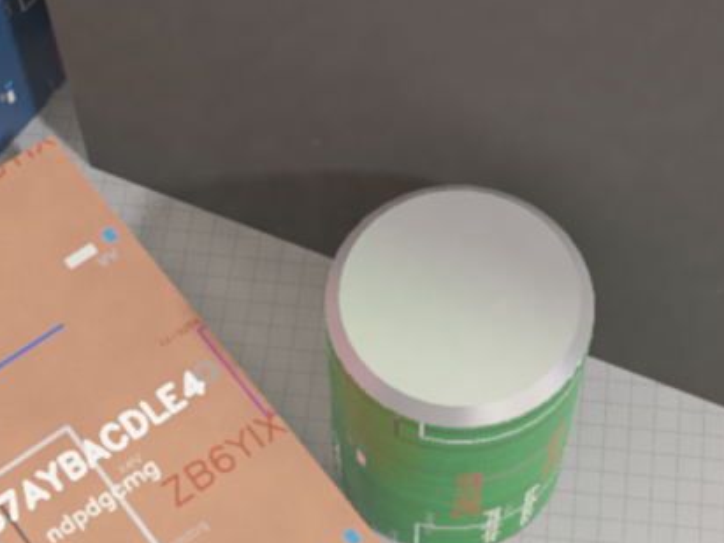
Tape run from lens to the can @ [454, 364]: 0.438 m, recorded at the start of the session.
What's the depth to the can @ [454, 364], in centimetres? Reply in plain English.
Relative to the camera, the can @ [454, 364] sits at a depth of 43.8 cm.
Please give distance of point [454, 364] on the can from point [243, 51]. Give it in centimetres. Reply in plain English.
The vector from point [454, 364] on the can to point [243, 51] has a length of 10 cm.
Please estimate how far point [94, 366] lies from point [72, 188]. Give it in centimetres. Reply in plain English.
The vector from point [94, 366] to point [72, 188] has a length of 5.5 cm.
